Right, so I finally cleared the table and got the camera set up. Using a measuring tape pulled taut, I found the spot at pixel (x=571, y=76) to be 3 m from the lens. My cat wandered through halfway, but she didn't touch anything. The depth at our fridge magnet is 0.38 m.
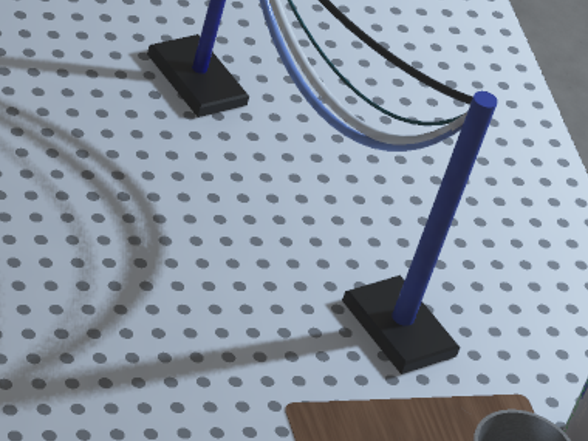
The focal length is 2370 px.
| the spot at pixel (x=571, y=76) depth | 3 m |
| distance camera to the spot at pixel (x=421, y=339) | 1.49 m |
